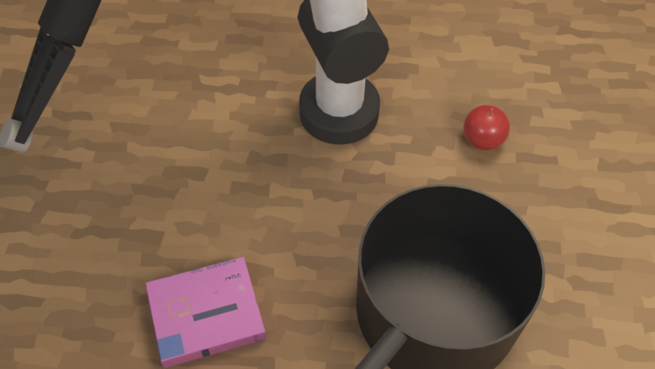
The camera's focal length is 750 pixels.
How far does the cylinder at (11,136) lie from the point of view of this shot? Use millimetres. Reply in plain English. The z-distance from the camera to the cylinder at (11,136) is 845 millimetres.
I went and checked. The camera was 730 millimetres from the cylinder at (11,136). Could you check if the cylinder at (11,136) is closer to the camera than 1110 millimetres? yes
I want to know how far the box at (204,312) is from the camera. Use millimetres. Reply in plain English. Along the camera's viewing axis, the box at (204,312) is 753 millimetres out.
